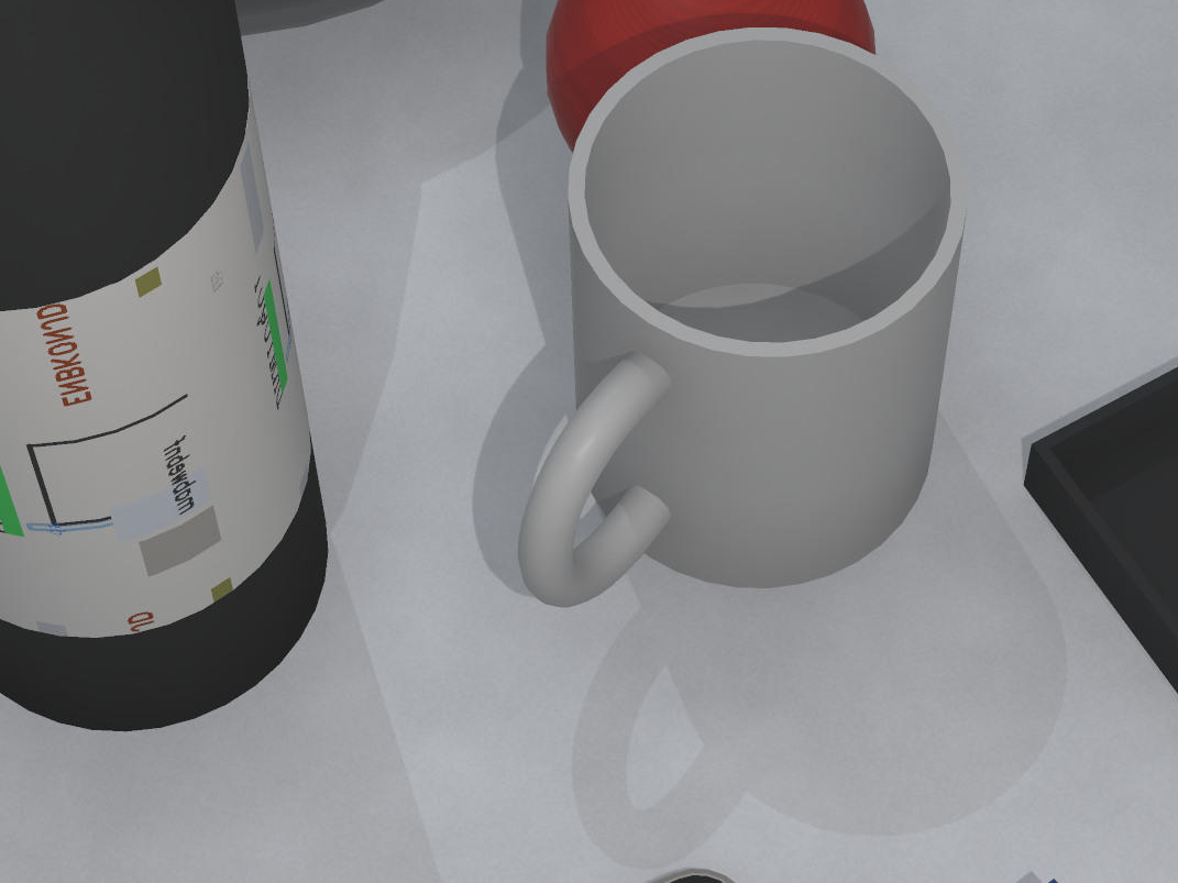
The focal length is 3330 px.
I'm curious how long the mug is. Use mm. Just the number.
112
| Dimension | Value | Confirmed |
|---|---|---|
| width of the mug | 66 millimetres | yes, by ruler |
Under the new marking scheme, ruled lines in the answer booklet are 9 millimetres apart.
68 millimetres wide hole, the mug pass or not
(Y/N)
Y
